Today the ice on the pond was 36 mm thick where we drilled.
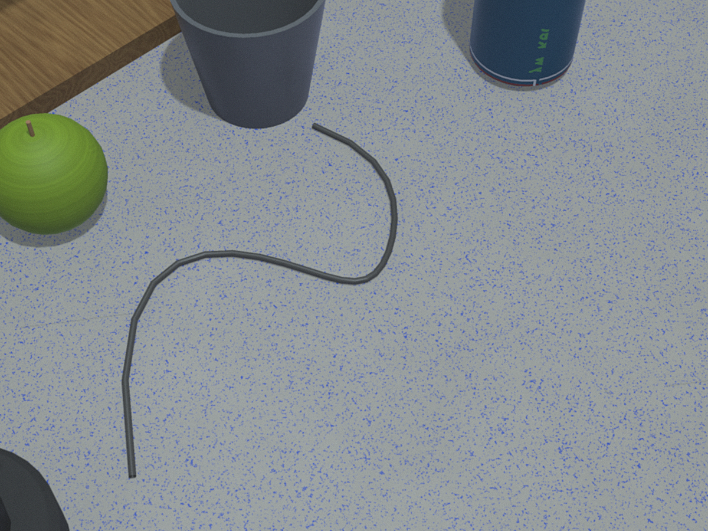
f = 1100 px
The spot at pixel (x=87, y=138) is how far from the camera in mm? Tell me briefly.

It's roughly 595 mm from the lens.

